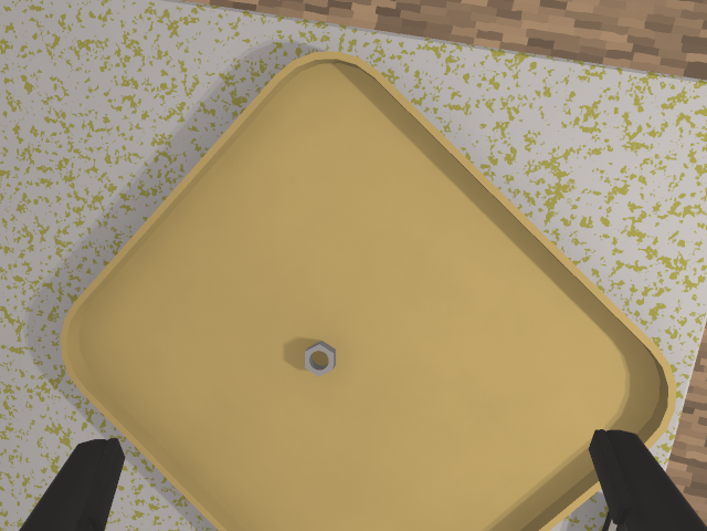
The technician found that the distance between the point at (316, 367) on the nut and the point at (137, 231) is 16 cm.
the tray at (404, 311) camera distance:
47 cm
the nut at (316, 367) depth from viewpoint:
48 cm
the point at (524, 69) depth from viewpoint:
44 cm
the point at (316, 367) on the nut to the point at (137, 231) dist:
16 cm
